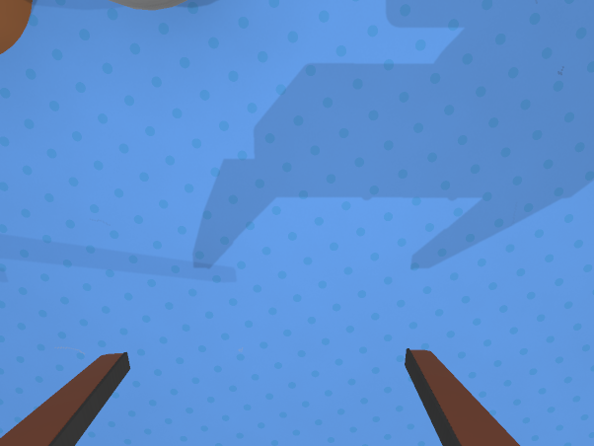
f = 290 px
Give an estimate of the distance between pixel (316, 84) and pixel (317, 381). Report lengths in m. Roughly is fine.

0.14 m.

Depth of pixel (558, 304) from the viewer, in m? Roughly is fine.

0.14 m.

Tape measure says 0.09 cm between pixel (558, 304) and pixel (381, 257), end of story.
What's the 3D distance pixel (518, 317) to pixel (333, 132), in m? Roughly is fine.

0.12 m.

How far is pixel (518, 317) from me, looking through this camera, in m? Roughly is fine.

0.14 m.

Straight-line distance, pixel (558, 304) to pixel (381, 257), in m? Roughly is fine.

That 0.09 cm doesn't fit this picture. I'd estimate 0.09 m.

